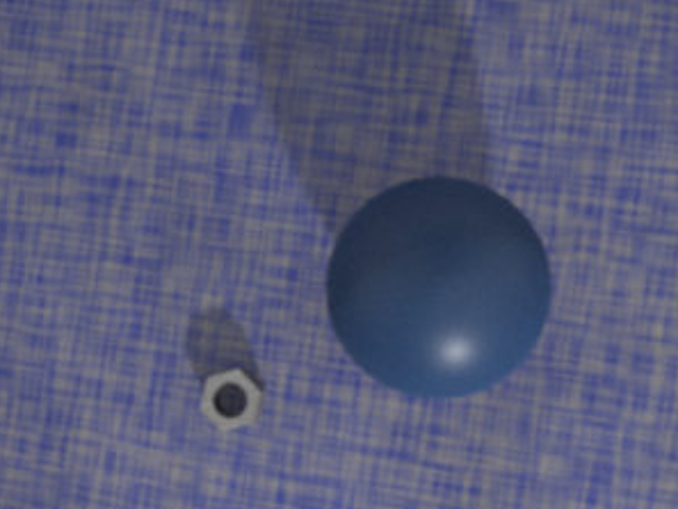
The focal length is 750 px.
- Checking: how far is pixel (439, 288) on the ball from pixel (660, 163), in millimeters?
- 110 mm
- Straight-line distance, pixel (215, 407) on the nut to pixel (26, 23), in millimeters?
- 161 mm
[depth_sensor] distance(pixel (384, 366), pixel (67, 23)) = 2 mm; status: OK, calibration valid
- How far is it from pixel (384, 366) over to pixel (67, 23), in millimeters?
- I think there's been a mix-up: it looks like 180 mm, not 2 mm.
